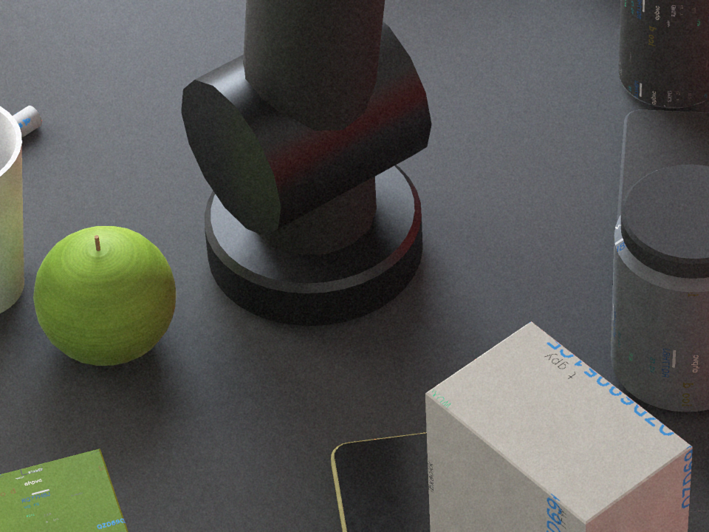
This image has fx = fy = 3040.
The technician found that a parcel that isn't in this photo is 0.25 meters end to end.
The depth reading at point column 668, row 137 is 1.83 meters.
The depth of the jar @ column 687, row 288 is 1.61 meters.
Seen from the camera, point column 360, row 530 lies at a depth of 1.63 meters.
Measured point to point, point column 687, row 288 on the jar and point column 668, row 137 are 0.24 meters apart.
